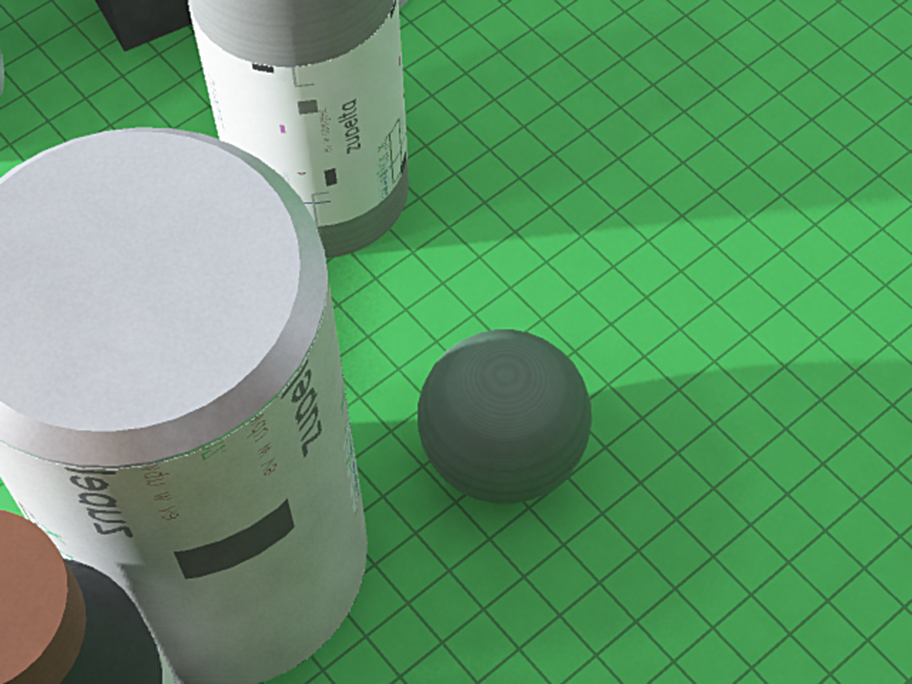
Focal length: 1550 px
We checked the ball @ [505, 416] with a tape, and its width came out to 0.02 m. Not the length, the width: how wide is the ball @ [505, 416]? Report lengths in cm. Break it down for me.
Actual span ≈ 2.0 cm (your figure)
There's nothing to calculate: the width is 2.0 cm.
